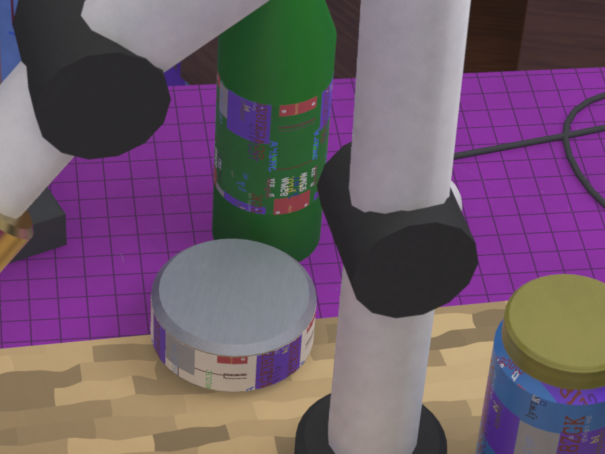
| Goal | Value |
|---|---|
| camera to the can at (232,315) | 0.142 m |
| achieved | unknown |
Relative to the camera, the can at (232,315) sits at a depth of 1.076 m.
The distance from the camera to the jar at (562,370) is 0.943 m.
